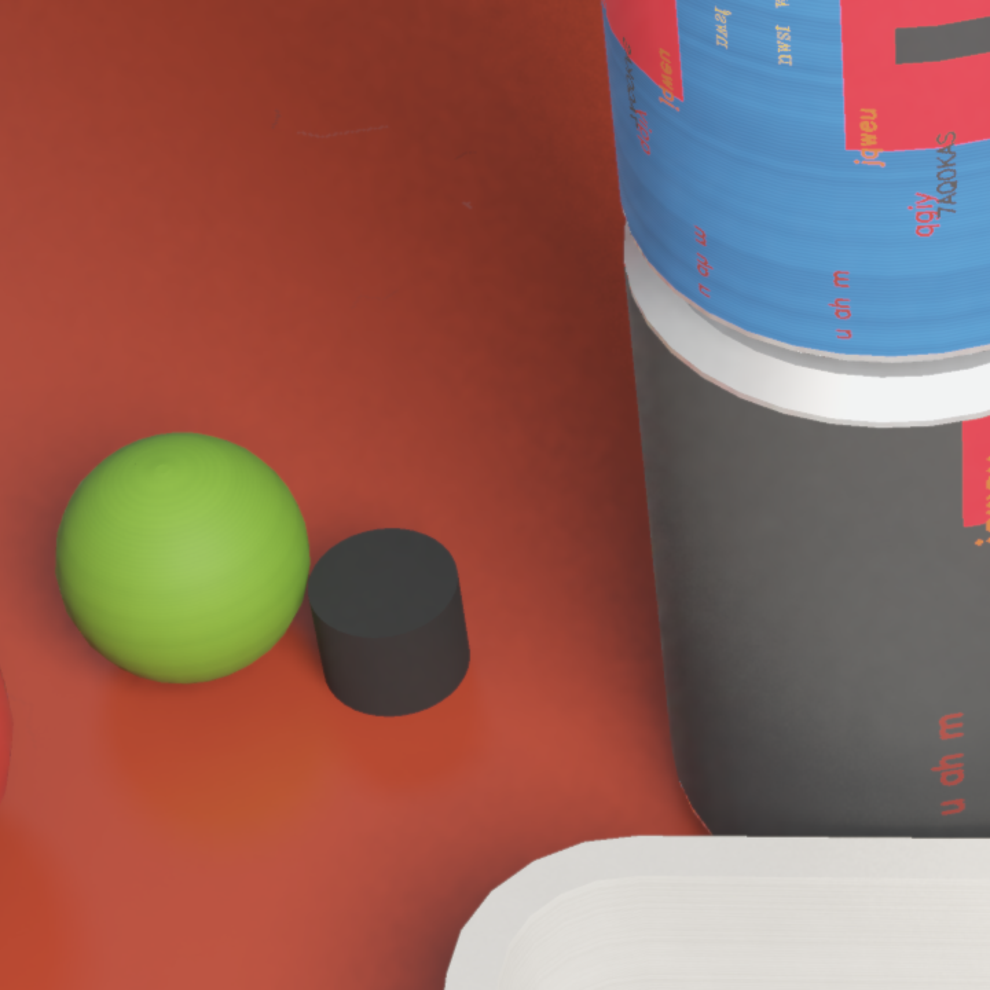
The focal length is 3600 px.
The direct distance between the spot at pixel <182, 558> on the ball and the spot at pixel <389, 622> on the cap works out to 1.3 in.
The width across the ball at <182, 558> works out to 1.5 in.
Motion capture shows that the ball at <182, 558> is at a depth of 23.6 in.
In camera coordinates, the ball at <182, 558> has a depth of 23.6 in.
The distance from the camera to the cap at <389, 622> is 24 in.
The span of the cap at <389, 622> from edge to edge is 1 in.
